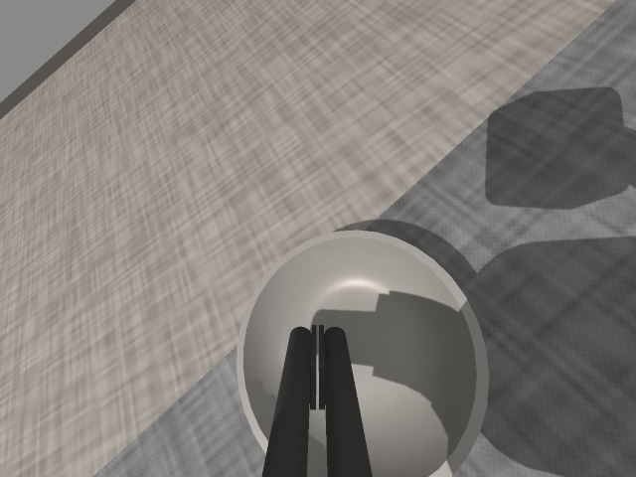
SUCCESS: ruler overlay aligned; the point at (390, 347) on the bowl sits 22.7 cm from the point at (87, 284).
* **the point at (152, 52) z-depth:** 30.6 cm
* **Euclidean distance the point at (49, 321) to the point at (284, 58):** 27.5 cm
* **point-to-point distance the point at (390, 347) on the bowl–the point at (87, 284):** 22.7 cm
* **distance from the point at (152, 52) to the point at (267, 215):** 28.1 cm
